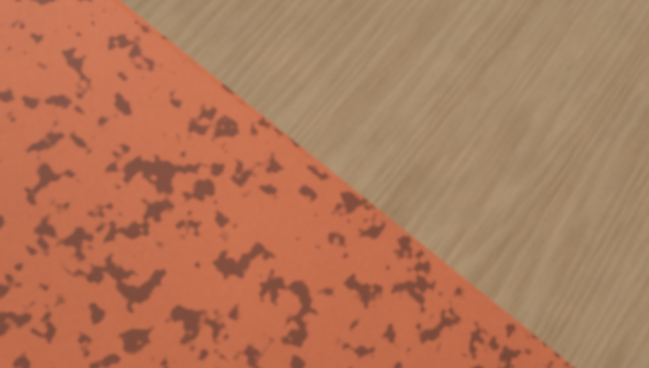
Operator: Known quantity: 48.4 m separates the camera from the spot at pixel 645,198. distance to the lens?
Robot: 48.4 m can't be right. It looks like about 48.4 inches.
